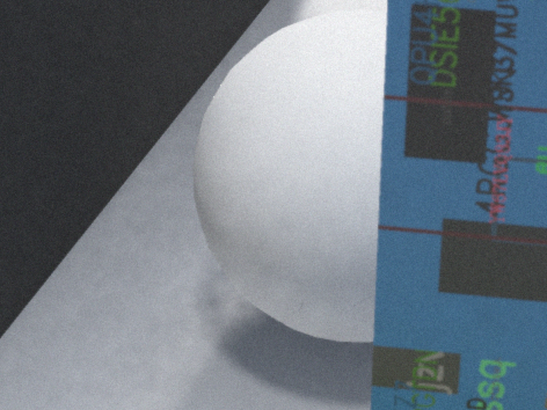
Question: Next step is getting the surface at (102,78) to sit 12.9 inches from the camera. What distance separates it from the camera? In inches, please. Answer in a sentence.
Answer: The surface at (102,78) sits about 16.3 inches away.

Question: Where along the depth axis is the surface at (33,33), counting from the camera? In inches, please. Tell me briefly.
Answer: Estimated at 15 inches.

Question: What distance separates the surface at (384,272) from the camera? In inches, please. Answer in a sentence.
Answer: The depth is 9.6 inches.

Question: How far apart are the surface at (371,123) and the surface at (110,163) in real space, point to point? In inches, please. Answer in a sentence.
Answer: I'd say 3.1 inches.

